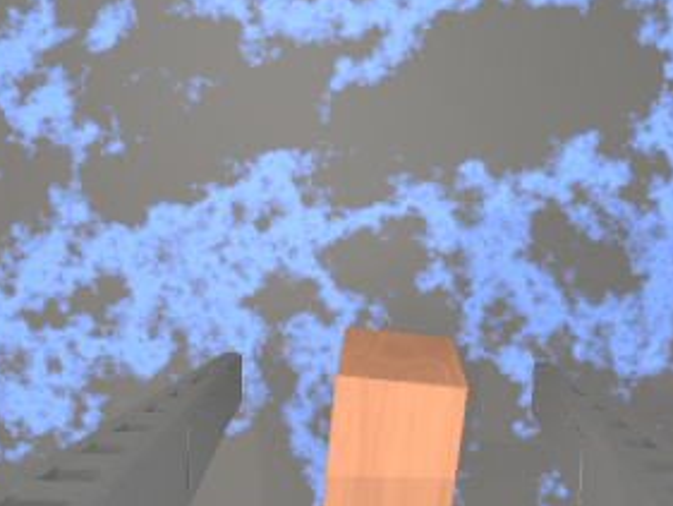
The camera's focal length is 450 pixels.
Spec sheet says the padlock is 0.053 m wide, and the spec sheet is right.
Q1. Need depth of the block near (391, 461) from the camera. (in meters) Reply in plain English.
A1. 0.129 m or so.

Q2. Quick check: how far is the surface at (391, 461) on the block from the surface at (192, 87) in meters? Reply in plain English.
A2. They're about 0.12 m apart.

